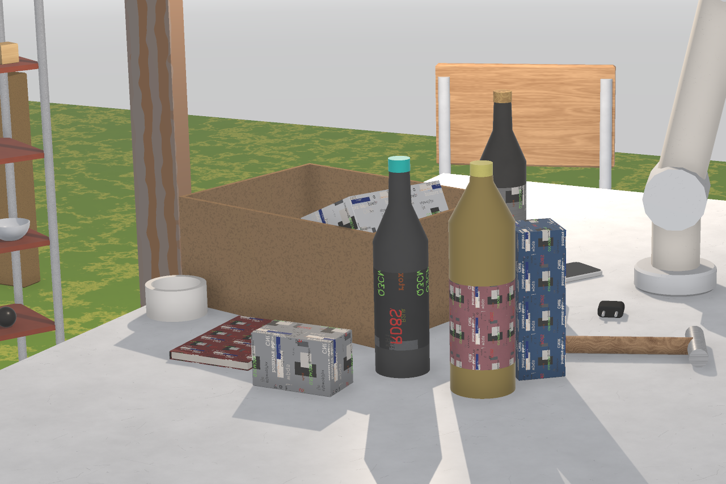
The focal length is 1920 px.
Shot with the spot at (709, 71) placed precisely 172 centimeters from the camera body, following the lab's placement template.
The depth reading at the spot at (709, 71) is 172 centimeters.
